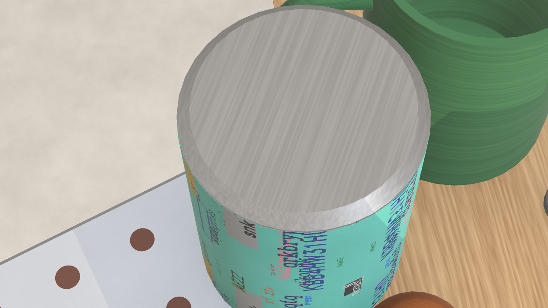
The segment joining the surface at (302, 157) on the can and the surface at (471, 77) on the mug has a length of 7.1 centimeters.
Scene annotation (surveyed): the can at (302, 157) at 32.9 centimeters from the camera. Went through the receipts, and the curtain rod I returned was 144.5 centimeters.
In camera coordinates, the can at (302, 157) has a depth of 32.9 centimeters.
